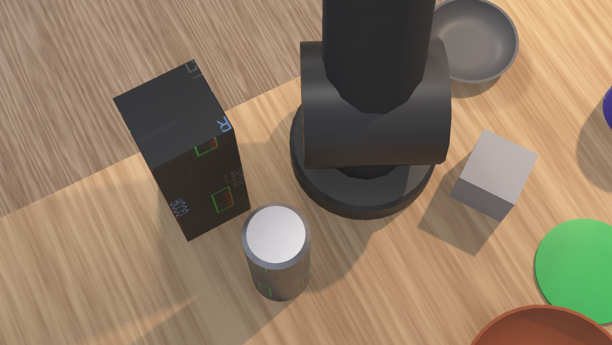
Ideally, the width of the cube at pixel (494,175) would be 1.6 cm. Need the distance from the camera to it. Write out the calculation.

Actual size ~ 5.4 cm
Edge pixels: (466, 162), (521, 189)
Size in the image = sqrt((521 - 466)**2 + (189 - 162)**2) = 61 px
Focal length ~ 800 px
Distance = focal length * actual size / size in the image = 800 * 5.4 / 61 = 70.8 cm
